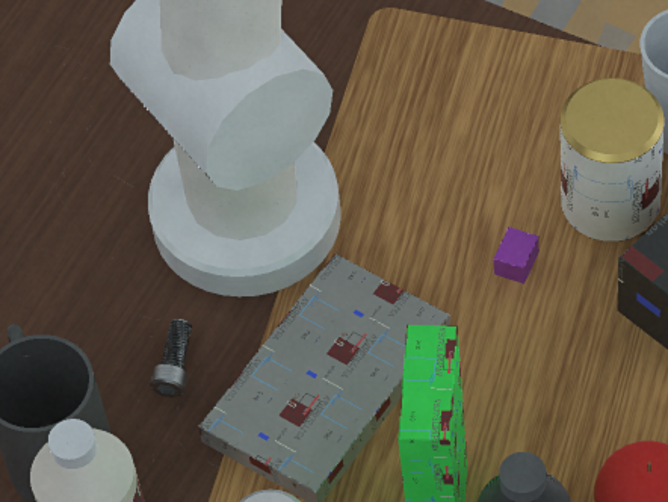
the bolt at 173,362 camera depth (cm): 203
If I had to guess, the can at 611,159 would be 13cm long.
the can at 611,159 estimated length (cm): 12
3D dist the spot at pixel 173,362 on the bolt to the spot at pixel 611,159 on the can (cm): 34
